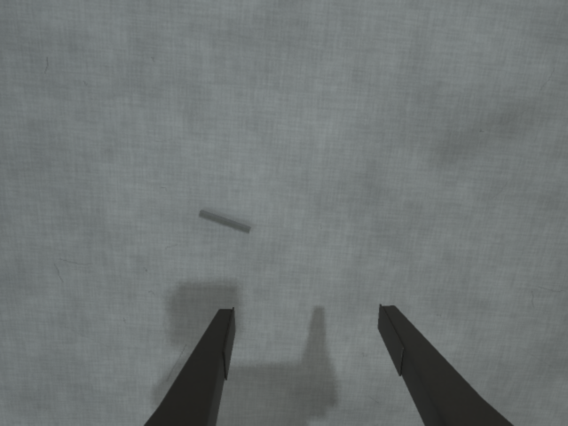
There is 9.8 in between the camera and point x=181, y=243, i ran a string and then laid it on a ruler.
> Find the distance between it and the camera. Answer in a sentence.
Seen from the camera, point x=181, y=243 lies at a depth of 9.8 in.
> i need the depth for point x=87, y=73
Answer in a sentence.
Point x=87, y=73 sits 8.6 in from the camera.
